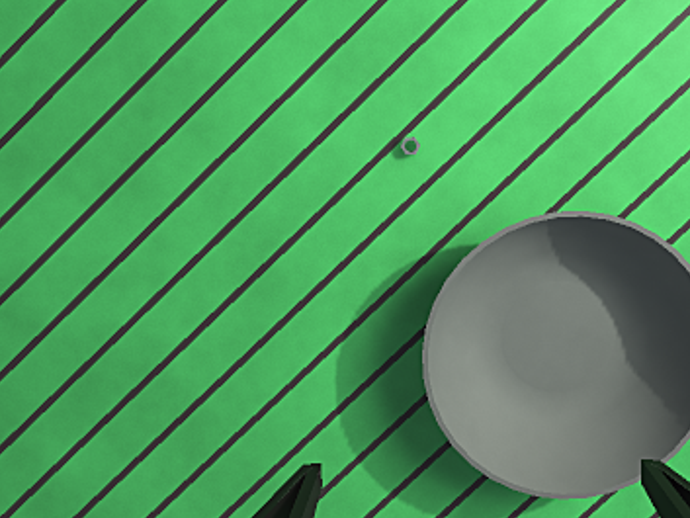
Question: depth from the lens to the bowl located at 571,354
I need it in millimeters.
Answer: 404

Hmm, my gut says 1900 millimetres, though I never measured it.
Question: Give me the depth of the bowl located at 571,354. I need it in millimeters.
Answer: 404

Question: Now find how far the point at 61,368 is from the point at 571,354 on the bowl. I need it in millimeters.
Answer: 306

